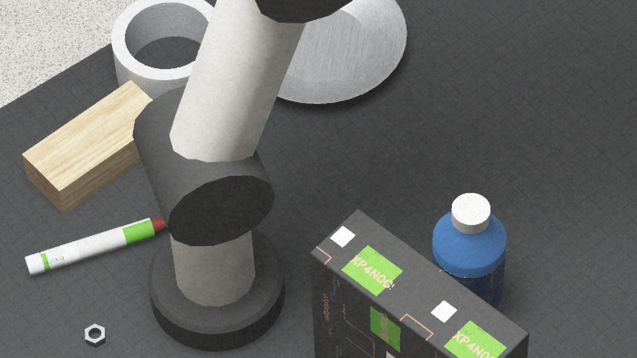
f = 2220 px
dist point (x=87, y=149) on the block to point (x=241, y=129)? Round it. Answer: ~0.3 m
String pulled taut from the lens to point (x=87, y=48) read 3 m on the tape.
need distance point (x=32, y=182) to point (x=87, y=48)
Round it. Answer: ~1.1 m
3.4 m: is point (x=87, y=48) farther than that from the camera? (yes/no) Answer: no
